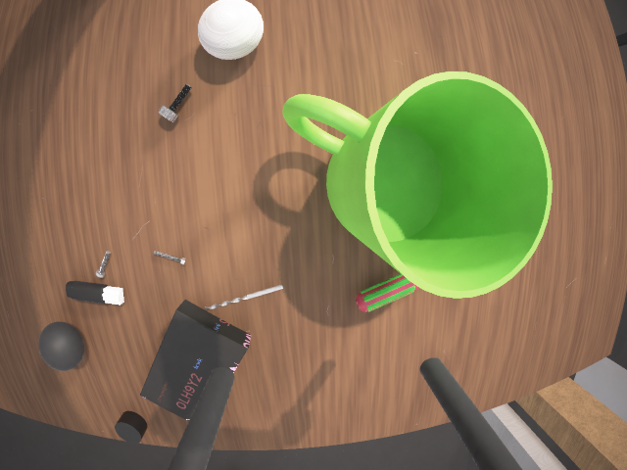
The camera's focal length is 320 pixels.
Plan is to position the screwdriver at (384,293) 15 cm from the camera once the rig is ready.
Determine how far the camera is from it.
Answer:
about 21.1 cm
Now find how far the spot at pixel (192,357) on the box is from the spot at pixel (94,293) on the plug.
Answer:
about 9.2 cm
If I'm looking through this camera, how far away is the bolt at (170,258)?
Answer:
about 20.7 cm
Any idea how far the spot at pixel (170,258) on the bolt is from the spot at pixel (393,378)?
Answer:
about 20.1 cm
